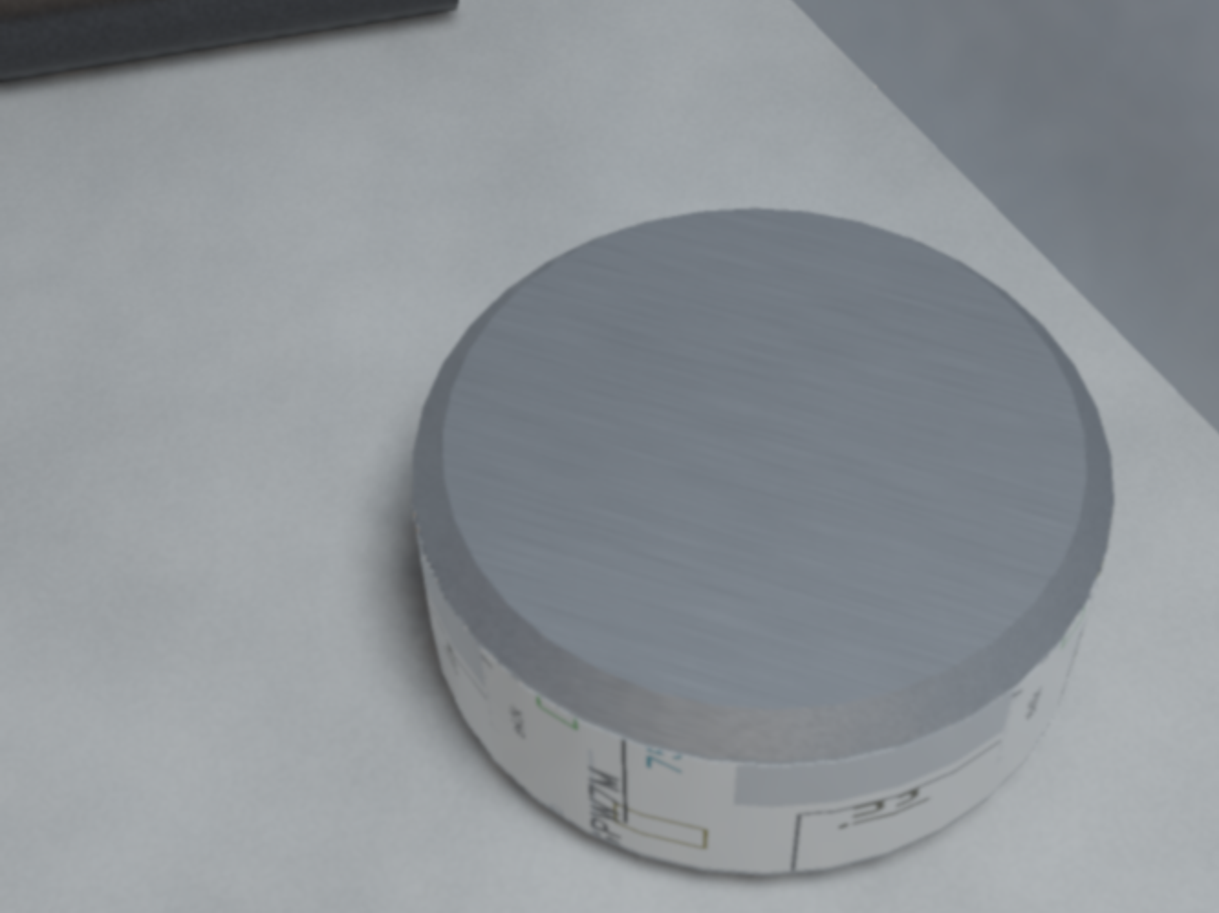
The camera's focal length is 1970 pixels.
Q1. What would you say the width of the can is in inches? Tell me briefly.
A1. The can has a width of 3.2 in.

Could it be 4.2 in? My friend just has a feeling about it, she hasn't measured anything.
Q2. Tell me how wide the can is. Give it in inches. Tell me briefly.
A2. The width of the can is 3.2 in.

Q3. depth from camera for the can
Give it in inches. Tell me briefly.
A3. The range from the camera to the can is 8.9 in.

